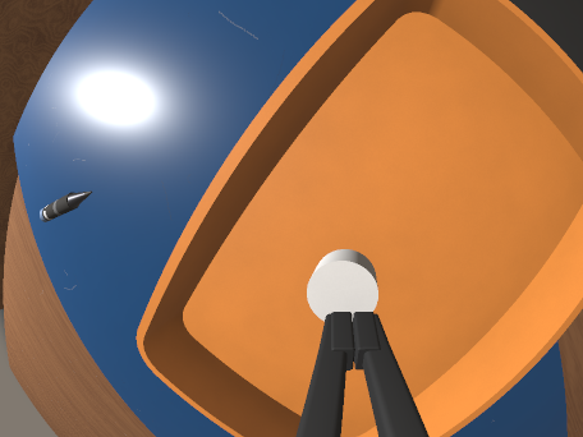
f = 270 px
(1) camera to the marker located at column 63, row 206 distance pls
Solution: approx. 6.7 in
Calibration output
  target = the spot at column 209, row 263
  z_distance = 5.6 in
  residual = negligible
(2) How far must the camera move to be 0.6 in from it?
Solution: 5 in
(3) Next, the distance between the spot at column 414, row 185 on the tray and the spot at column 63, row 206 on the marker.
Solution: approx. 9.5 in
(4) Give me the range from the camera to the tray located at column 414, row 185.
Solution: approx. 4.5 in
